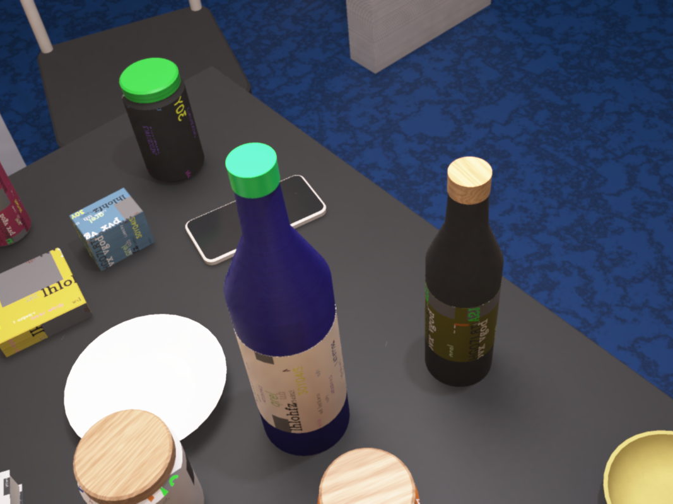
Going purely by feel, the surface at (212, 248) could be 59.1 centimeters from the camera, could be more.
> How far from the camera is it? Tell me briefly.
Depth: 82.2 centimeters.
